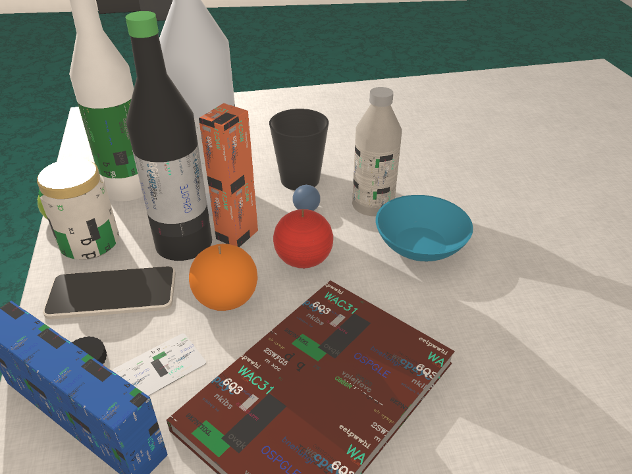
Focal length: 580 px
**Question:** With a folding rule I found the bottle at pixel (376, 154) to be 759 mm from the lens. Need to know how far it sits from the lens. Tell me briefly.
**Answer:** The depth of the bottle at pixel (376, 154) is 759 mm.

